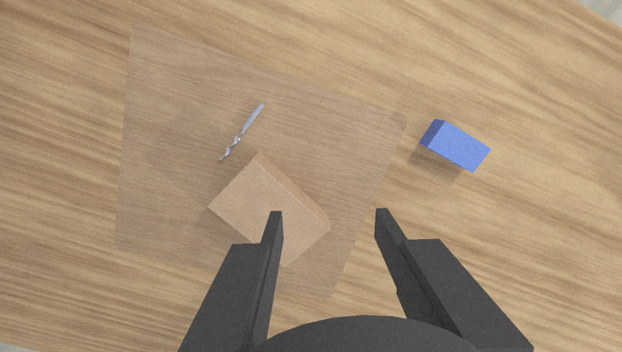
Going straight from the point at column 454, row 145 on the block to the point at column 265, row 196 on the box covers 7 inches.
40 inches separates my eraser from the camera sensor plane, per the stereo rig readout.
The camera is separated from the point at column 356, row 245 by 11 inches.
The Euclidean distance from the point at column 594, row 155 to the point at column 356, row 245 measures 10 inches.
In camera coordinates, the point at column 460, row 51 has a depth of 8 inches.
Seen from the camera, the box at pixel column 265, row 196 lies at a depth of 9 inches.
